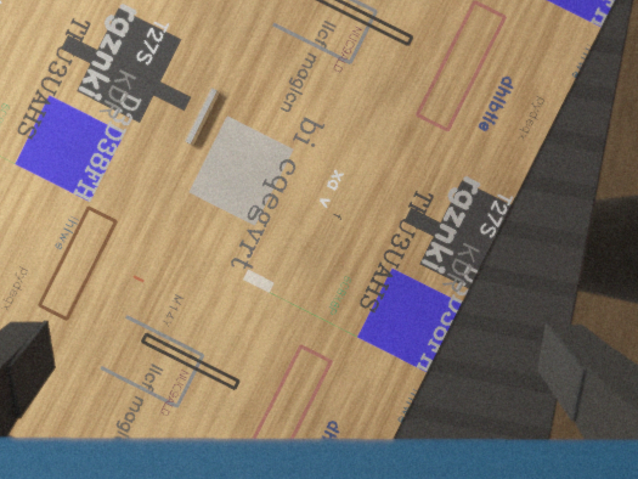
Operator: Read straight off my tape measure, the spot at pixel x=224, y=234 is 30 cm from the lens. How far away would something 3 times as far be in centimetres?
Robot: 90 cm
